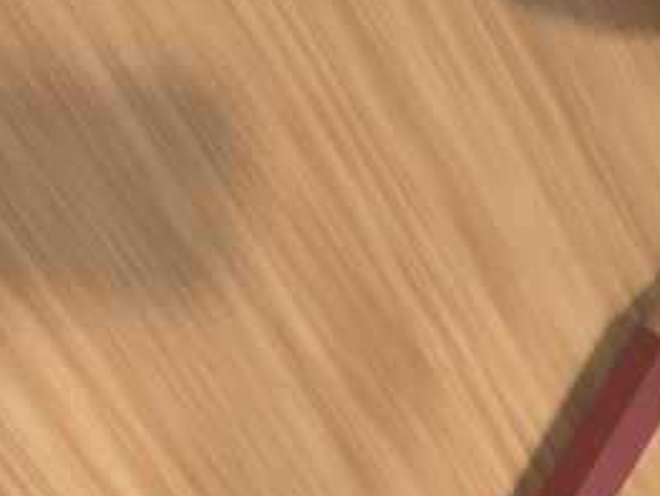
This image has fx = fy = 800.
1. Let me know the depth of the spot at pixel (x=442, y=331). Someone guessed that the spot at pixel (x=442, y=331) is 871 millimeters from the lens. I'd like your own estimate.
112 millimeters
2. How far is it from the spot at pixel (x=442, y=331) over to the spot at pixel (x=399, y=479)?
24 millimeters
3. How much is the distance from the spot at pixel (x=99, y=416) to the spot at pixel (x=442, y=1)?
74 millimeters
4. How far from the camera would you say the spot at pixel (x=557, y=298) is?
111 millimeters
